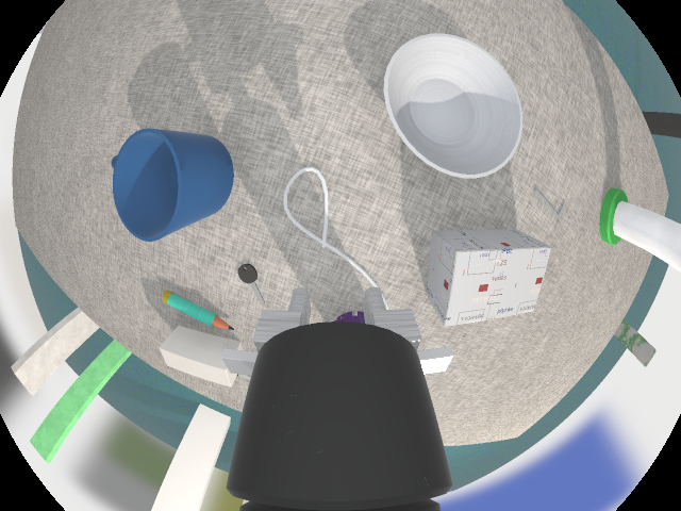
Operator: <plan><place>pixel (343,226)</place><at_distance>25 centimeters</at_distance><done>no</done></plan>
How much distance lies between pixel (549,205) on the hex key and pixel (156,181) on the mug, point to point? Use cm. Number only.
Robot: 42.6
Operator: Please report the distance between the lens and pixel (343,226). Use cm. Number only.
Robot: 21.2
